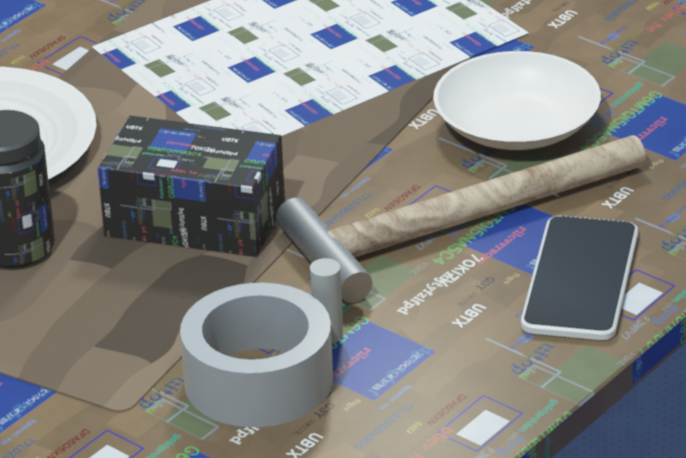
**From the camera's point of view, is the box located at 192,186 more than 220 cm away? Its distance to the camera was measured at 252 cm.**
Yes.

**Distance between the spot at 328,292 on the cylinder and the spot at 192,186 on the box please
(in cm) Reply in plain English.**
It comes to 17 cm.

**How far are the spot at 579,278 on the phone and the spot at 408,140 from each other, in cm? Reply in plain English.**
25 cm

